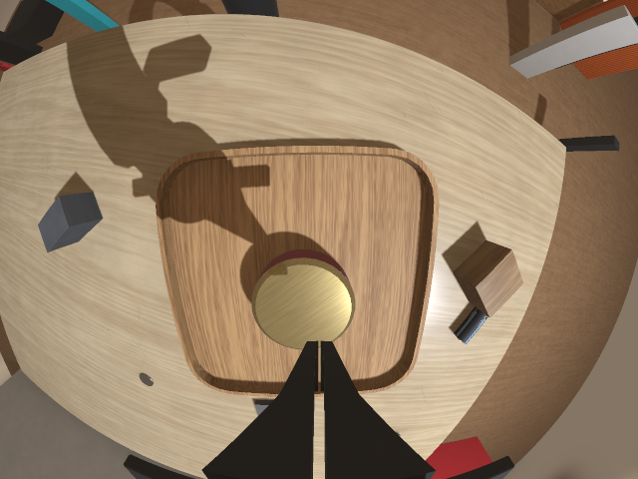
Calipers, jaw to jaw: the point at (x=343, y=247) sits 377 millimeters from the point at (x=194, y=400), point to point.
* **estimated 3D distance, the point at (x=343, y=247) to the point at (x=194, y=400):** 377 millimeters
